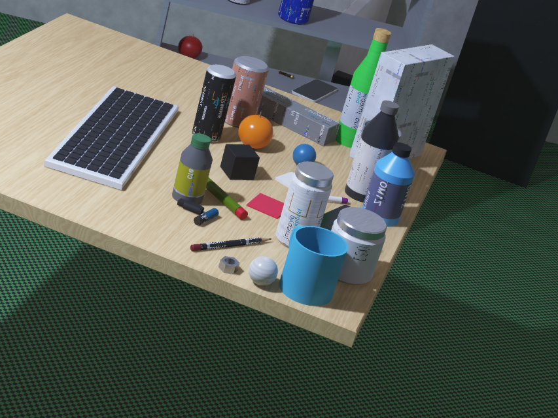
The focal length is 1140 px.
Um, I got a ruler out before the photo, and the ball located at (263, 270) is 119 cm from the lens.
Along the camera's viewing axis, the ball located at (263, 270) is 119 cm out.
